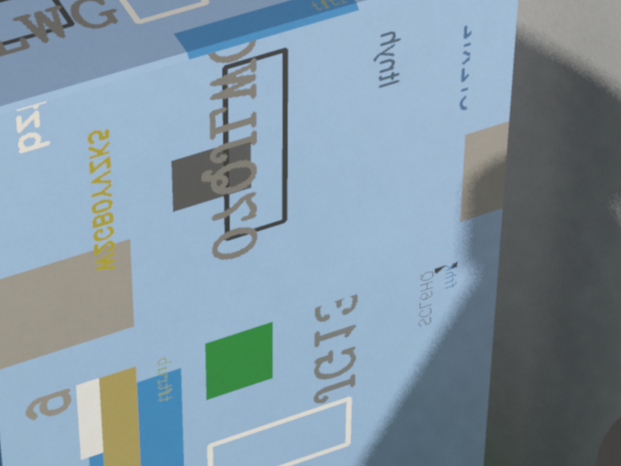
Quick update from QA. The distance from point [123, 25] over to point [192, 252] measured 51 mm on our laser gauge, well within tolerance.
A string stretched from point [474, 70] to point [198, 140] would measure 59 mm.
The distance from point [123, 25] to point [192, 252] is 51 mm.
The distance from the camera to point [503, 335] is 703 mm.
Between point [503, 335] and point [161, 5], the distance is 203 mm.
